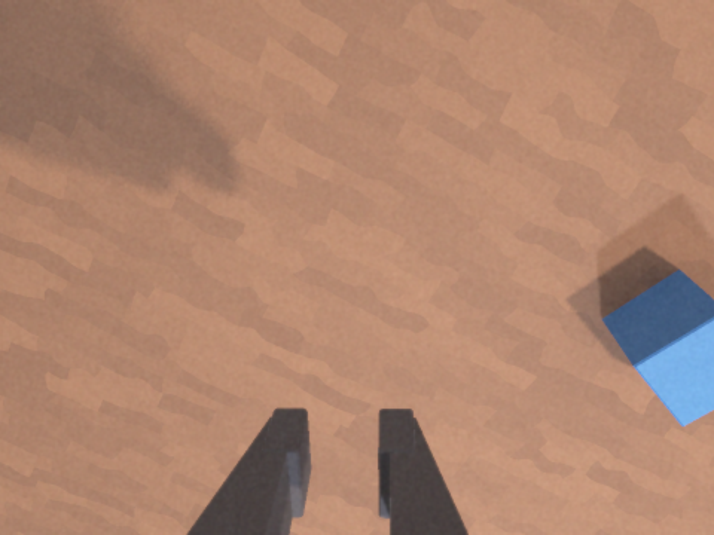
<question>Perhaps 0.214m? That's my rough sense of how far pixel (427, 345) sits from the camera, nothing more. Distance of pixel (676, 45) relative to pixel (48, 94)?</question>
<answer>approximately 0.24m</answer>
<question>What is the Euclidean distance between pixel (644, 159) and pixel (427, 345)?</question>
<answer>approximately 0.121m</answer>
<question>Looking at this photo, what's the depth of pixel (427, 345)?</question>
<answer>approximately 0.256m</answer>
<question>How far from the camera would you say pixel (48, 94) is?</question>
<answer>approximately 0.223m</answer>
